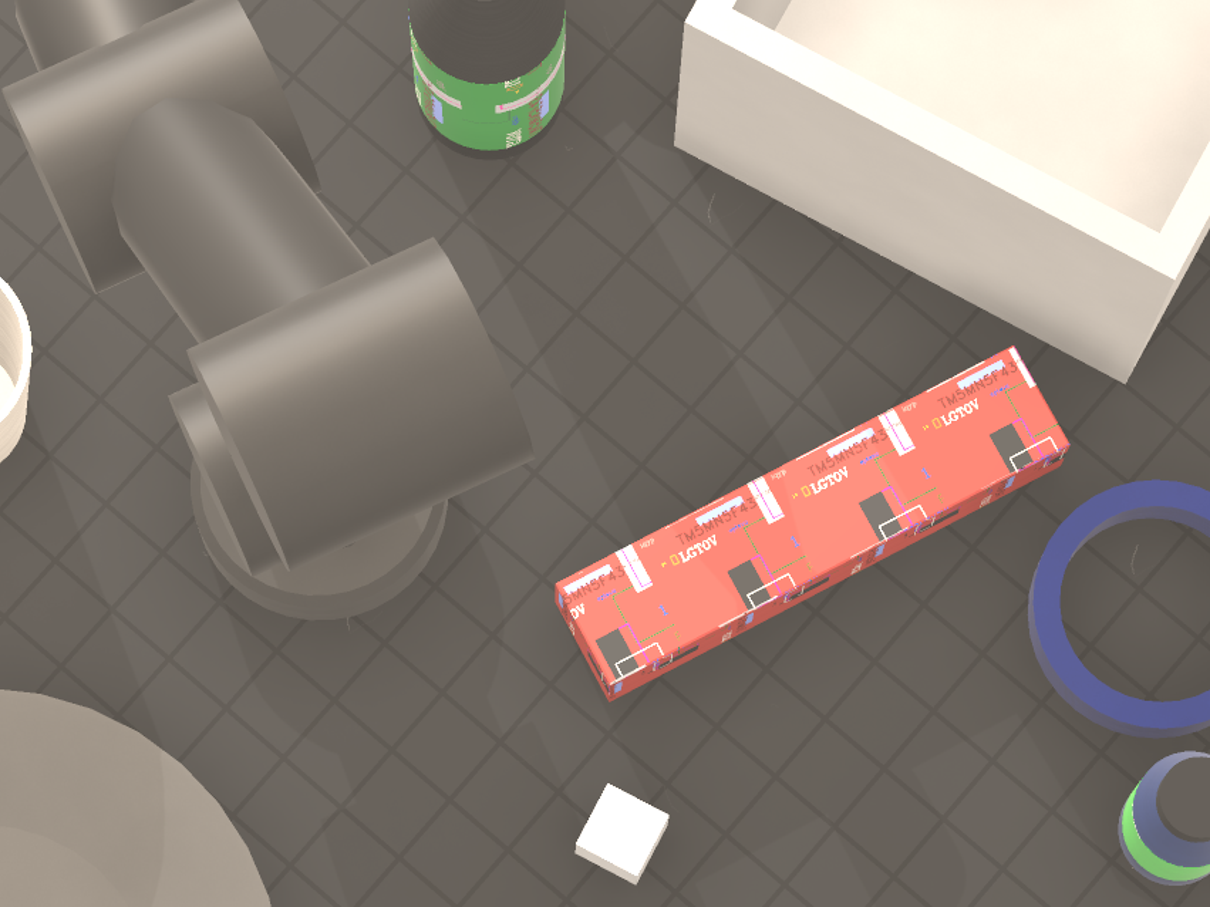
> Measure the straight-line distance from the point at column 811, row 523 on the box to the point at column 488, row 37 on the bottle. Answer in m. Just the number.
0.23
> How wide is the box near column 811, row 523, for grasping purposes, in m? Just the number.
0.05
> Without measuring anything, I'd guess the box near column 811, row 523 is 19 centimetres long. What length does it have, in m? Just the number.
0.2
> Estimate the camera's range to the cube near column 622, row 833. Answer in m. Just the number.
2.03
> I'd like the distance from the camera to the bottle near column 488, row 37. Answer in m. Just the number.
1.98
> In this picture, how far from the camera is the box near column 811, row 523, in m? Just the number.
2.04
